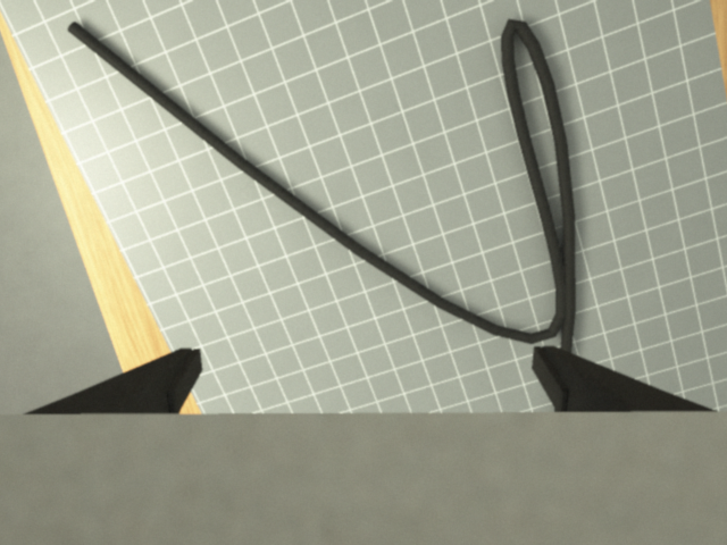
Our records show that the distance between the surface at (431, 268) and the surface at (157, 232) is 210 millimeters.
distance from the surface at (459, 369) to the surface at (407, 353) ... 44 millimeters
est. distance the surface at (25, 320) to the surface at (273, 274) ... 1276 millimeters
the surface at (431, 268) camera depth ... 439 millimeters
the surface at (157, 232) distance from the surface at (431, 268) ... 210 millimeters
